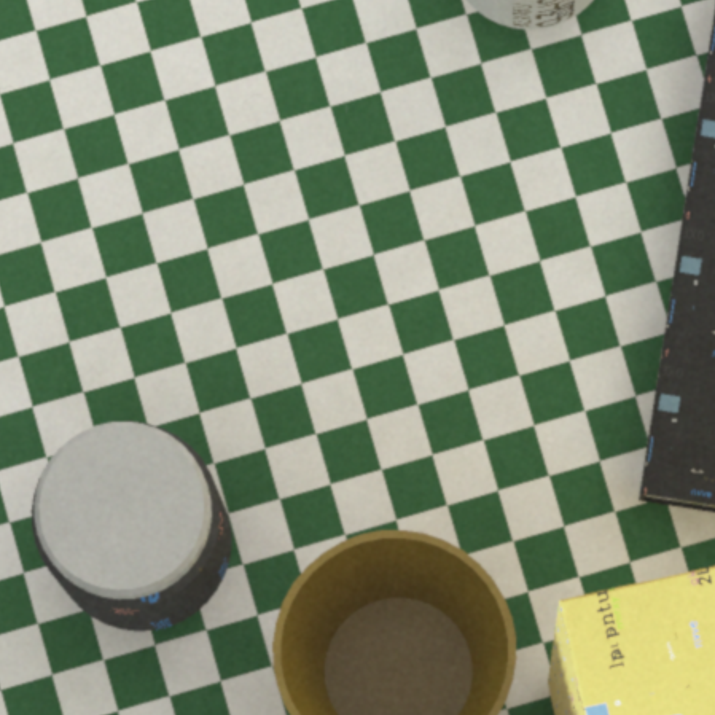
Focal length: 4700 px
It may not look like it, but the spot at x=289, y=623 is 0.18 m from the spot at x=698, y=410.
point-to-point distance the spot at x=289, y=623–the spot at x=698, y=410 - 0.18 m
